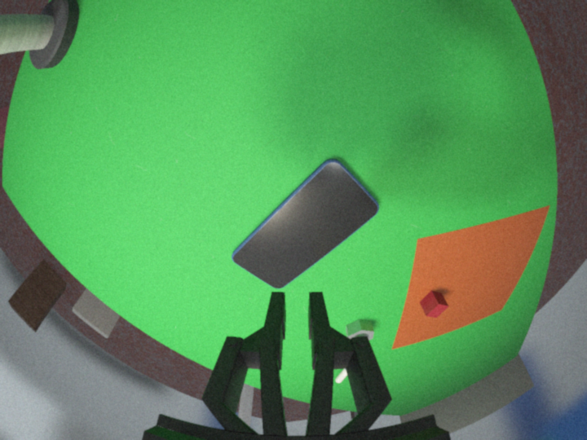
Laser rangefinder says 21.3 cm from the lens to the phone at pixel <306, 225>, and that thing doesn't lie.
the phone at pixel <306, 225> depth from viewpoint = 21.3 cm.
